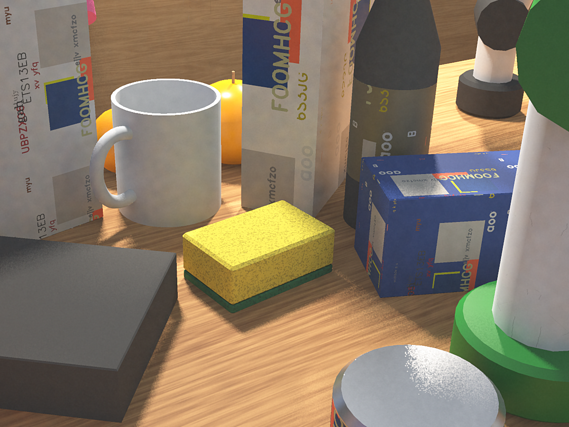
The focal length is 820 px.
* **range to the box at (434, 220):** 52.3 cm
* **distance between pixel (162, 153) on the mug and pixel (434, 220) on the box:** 20.1 cm
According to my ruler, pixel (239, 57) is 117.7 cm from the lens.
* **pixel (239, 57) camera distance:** 117.7 cm
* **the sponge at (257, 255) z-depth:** 52.1 cm
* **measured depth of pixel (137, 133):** 59 cm
